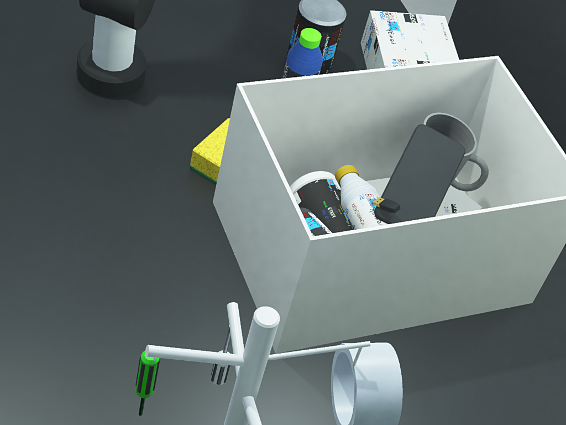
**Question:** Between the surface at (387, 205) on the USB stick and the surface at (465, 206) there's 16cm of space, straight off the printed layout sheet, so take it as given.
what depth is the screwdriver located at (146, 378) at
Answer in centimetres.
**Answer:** 80.3 cm

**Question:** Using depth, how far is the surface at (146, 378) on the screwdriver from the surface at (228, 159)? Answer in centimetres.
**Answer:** 33.9 cm

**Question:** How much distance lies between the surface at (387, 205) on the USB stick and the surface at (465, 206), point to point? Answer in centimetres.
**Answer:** 16 cm

